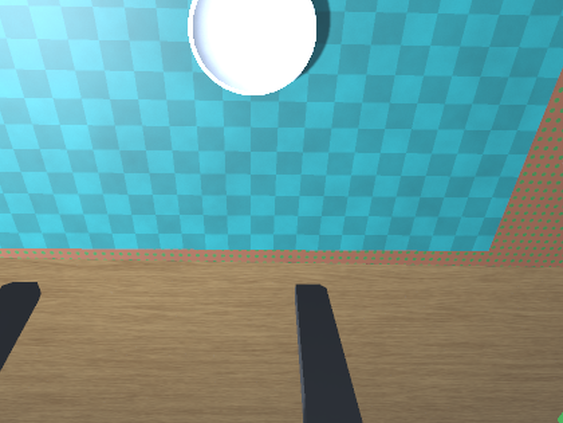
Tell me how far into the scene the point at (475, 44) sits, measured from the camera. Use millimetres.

About 355 mm

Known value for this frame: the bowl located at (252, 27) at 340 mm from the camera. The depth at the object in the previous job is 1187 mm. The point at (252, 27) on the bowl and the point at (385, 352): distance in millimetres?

About 1577 mm

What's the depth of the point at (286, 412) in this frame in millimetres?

About 1913 mm

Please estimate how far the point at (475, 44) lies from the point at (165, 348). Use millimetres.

About 1547 mm

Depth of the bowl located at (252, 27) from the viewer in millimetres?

340 mm

